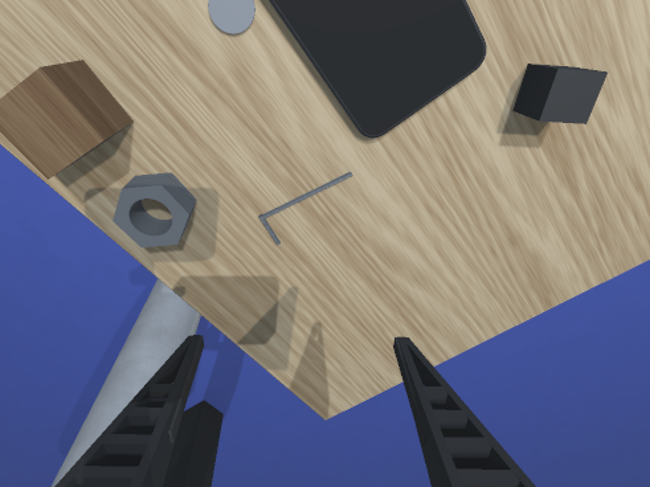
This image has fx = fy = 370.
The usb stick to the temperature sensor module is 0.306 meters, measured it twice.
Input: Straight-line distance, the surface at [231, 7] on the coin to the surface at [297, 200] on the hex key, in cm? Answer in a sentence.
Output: The 3D distance between the surface at [231, 7] on the coin and the surface at [297, 200] on the hex key comes to 11 cm.
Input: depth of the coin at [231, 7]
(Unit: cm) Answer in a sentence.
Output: The coin at [231, 7] has a depth from the camera of 17 cm.
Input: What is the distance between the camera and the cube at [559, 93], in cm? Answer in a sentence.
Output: The cube at [559, 93] sits 18.5 cm from the camera.
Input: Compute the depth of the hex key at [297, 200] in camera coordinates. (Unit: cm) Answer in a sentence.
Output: The hex key at [297, 200] is at a depth of 22.7 cm.
